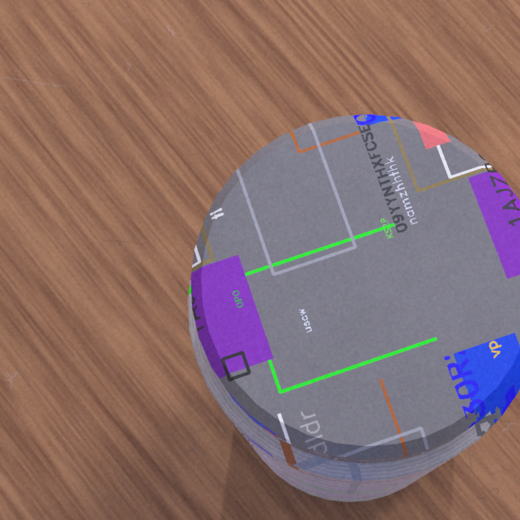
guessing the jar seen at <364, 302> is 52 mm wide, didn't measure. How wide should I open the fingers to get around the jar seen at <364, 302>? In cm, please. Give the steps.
Distance: about 20.1 cm
Opposite edges: (214, 397), (516, 196)
Size in pixels = sqrt((516 - 214)^2 + (397 - 196)^2) = 363 px
Focal length: about 1140 px
Physical size = distance * size in pixels / focal length = 20.1 * 363 / 1140 = 6.4 cm
